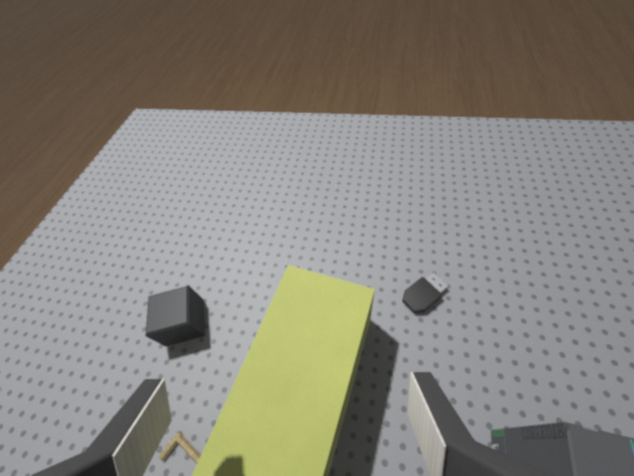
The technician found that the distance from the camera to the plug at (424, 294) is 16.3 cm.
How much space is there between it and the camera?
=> 16.3 cm
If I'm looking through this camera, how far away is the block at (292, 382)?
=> 11.4 cm
